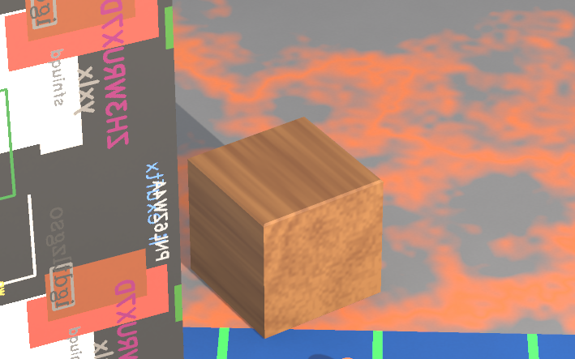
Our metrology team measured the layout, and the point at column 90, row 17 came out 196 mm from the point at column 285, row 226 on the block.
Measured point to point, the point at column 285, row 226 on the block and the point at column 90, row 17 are 196 mm apart.
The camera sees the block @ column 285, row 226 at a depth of 775 mm.
